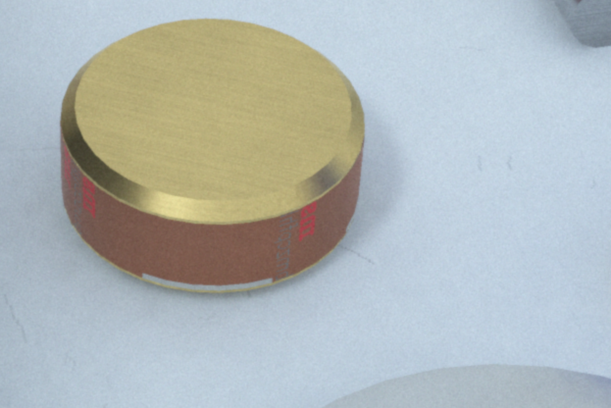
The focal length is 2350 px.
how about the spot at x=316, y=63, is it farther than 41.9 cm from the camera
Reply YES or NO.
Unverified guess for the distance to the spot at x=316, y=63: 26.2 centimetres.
YES
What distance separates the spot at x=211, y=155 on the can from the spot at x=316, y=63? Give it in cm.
5
